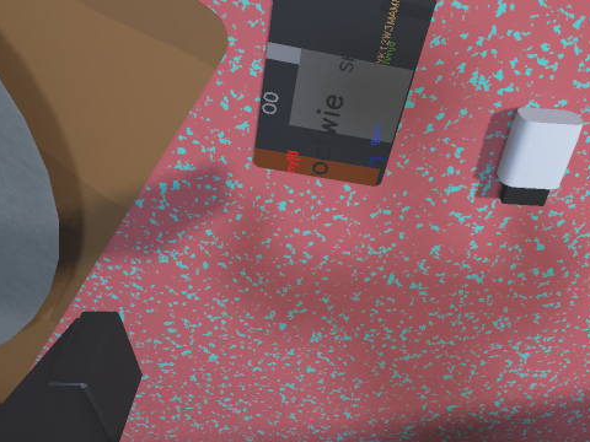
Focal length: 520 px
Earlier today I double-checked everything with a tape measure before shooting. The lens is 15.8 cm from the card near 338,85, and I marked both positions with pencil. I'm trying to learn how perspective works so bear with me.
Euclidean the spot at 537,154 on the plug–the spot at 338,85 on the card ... 6.6 cm
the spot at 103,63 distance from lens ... 15.9 cm
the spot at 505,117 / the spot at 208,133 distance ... 9.7 cm
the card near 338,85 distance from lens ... 15.8 cm
